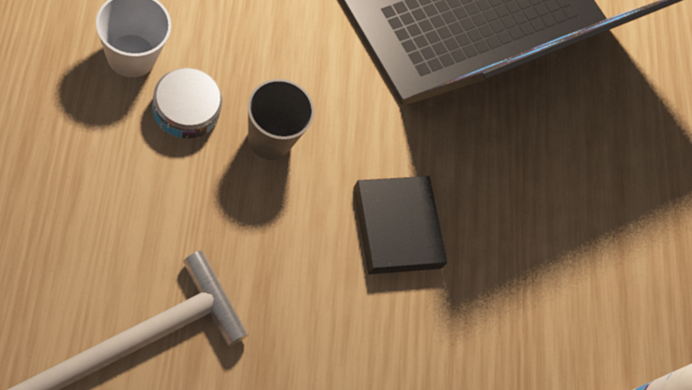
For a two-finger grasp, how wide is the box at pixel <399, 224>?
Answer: 9.9 cm
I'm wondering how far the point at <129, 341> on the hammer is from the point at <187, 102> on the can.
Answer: 29.6 cm
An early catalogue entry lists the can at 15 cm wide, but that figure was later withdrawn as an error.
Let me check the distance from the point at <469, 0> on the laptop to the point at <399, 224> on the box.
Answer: 36.2 cm
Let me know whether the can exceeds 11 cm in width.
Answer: no
